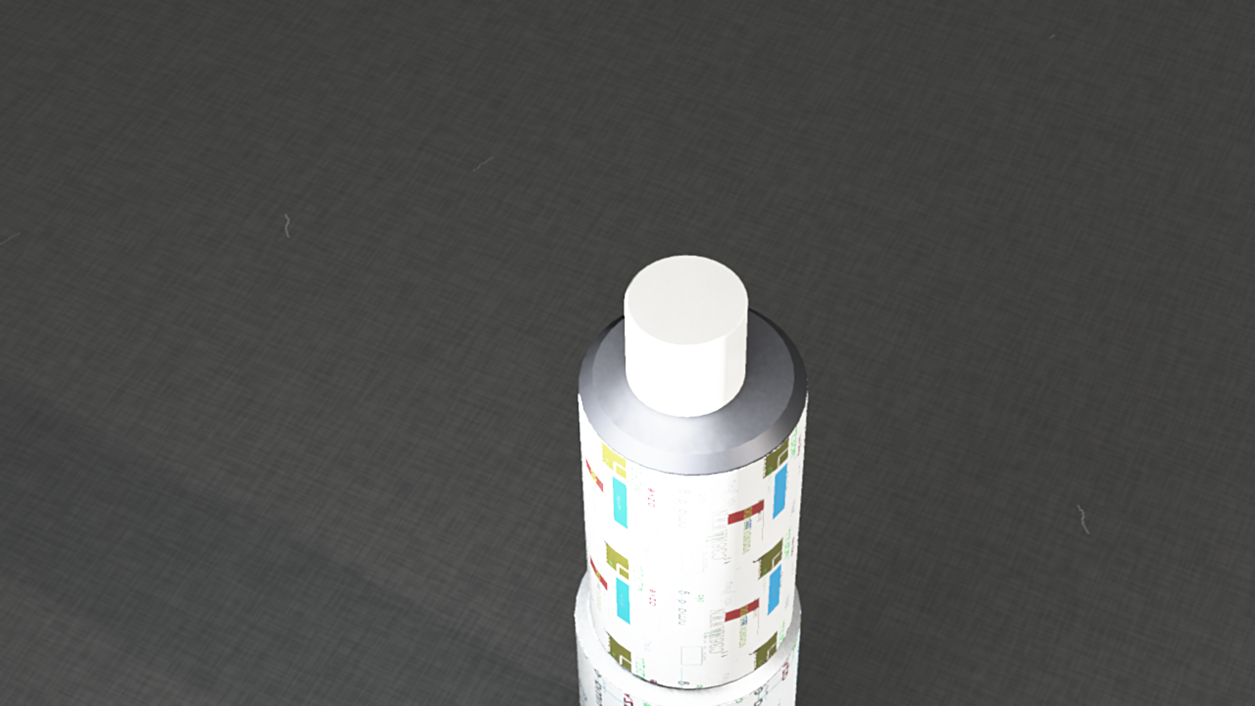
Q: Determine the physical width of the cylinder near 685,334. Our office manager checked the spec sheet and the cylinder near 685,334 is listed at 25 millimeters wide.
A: 25 millimeters
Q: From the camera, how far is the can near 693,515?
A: 519 millimeters
